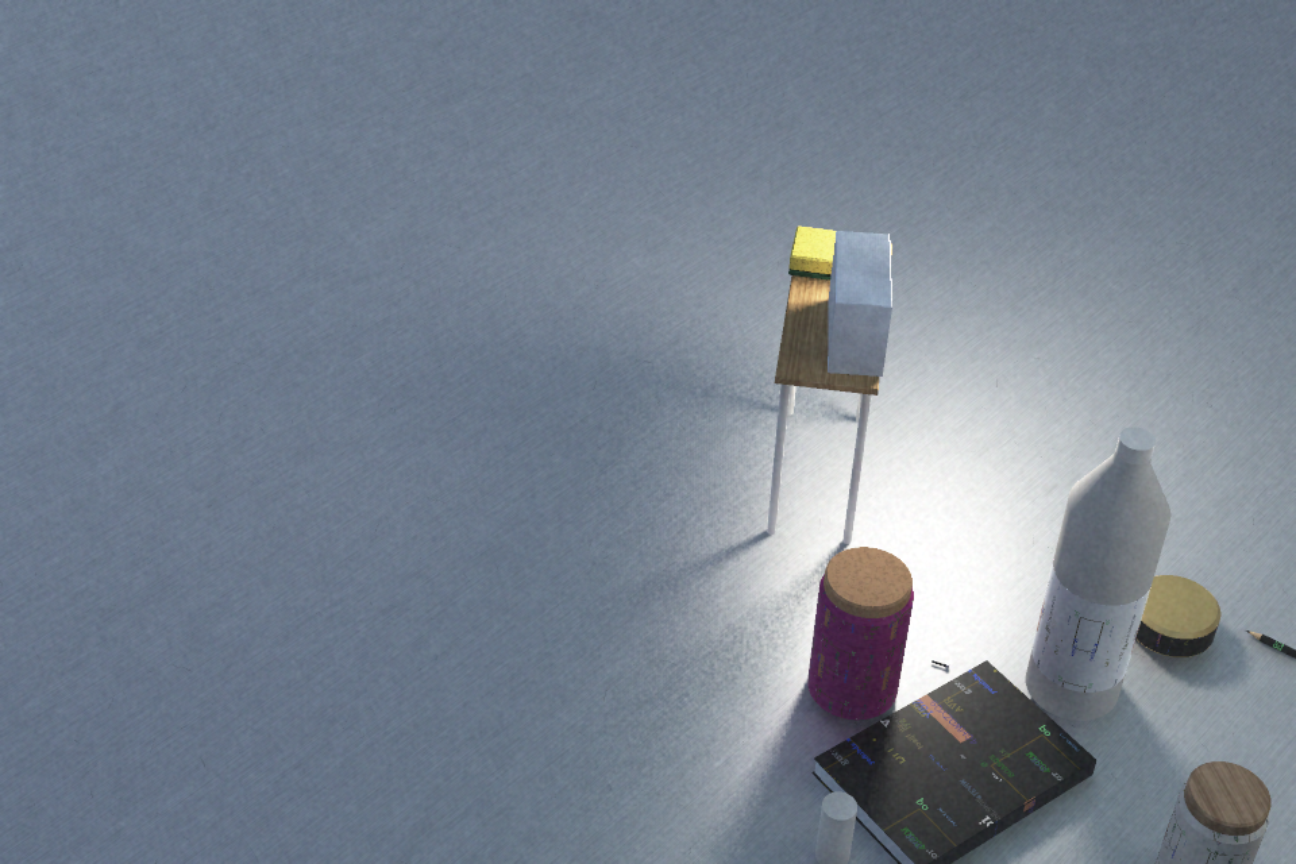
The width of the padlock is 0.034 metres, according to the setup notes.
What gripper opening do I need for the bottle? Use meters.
Probably around 0.09 metres.
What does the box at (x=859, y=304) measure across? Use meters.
I'd put it at 0.06 metres.
